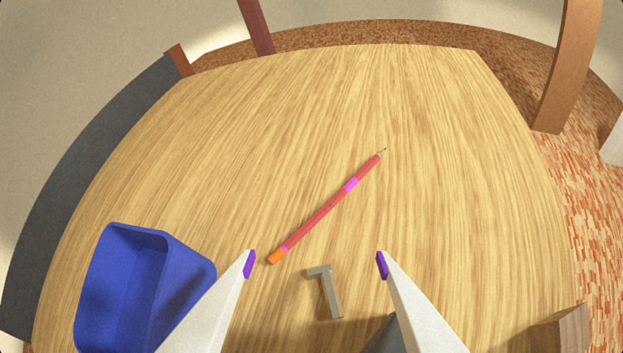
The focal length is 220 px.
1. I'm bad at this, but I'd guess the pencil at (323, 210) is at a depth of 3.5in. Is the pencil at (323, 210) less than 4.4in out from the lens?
No
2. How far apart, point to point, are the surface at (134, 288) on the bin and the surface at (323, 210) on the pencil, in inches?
~8.9in
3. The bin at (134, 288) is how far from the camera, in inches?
~6.5in
